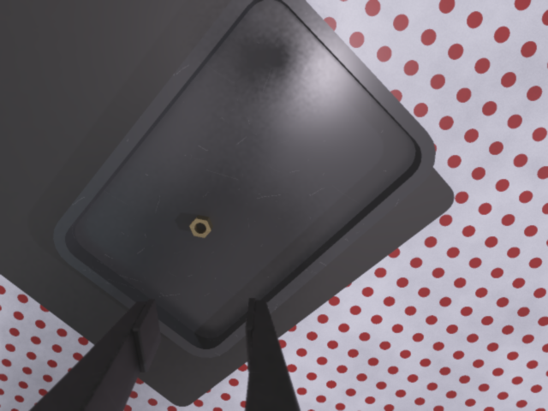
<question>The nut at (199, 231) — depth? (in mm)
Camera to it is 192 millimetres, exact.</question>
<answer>192 millimetres.</answer>
